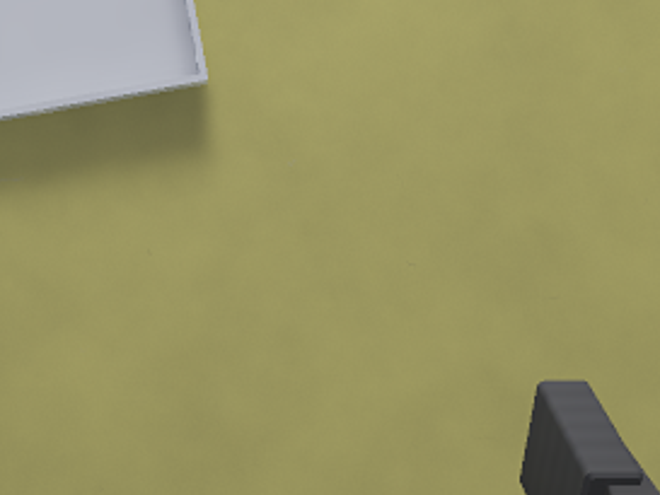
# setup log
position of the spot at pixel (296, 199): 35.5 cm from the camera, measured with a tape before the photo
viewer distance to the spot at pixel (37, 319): 34 cm.
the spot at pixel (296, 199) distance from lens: 35.5 cm.
